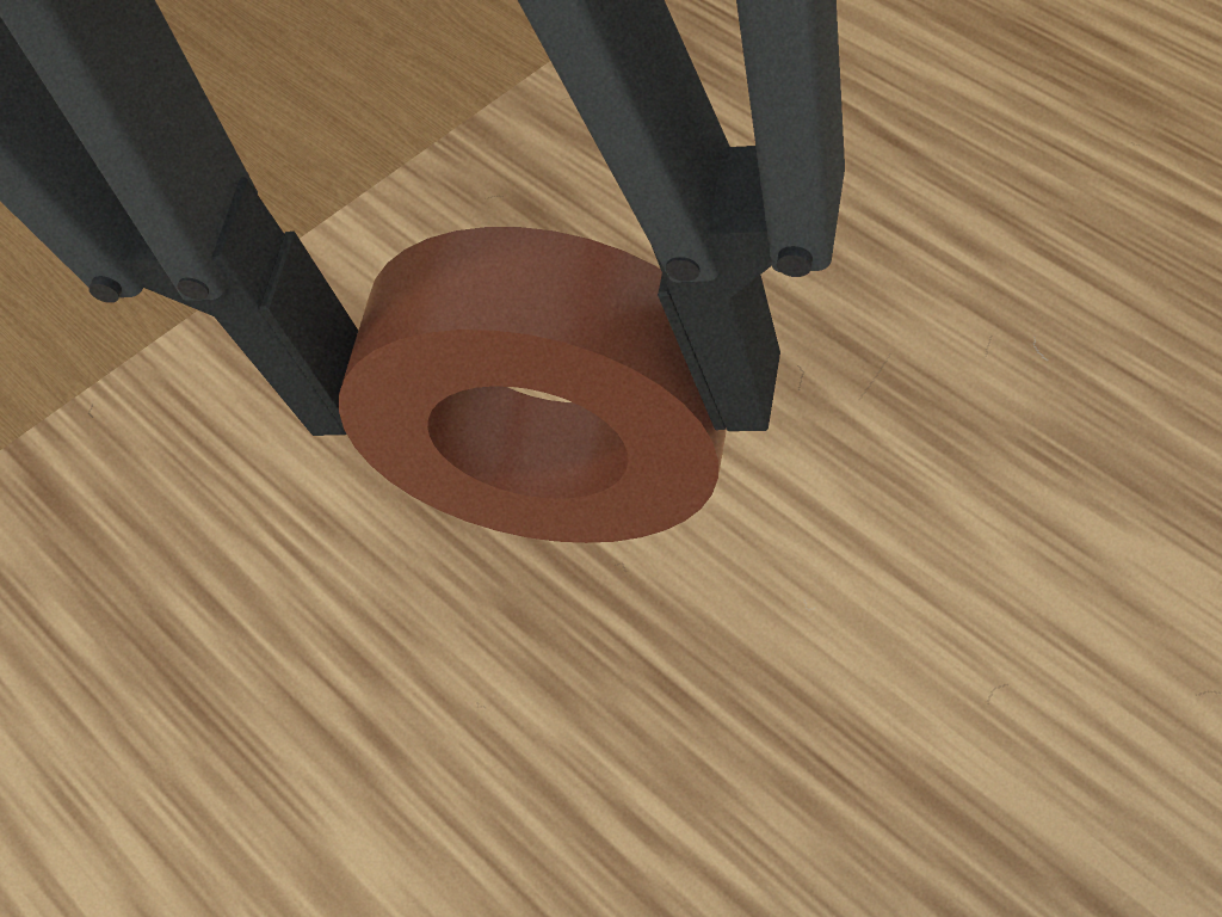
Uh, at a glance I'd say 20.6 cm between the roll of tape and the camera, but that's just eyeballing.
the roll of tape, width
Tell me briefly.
roughly 5.5 cm
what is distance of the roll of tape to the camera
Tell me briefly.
Depth: 27.1 cm.
